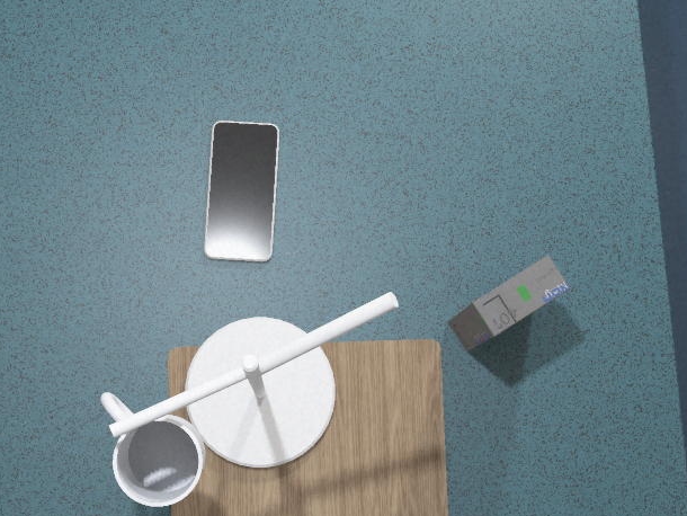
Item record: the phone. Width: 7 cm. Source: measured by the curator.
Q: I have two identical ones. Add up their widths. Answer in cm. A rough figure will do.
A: 14 cm
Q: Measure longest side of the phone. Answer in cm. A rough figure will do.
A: 15 cm
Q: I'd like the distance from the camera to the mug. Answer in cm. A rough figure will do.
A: 102 cm
